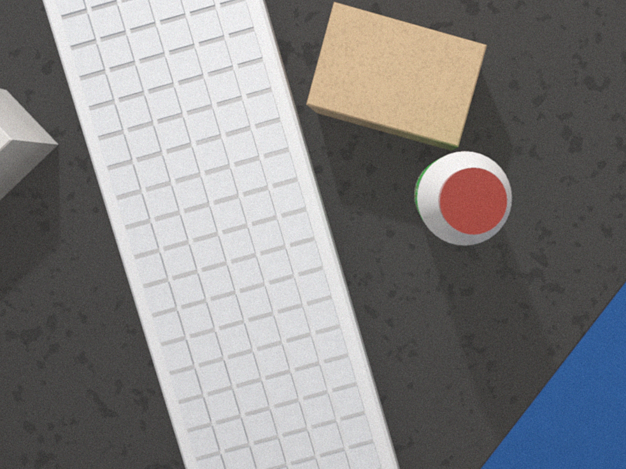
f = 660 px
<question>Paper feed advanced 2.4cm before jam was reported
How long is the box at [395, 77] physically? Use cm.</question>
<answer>about 8.9 cm</answer>
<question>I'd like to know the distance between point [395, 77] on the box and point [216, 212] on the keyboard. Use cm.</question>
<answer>about 13.9 cm</answer>
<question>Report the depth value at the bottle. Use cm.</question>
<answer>about 29.2 cm</answer>
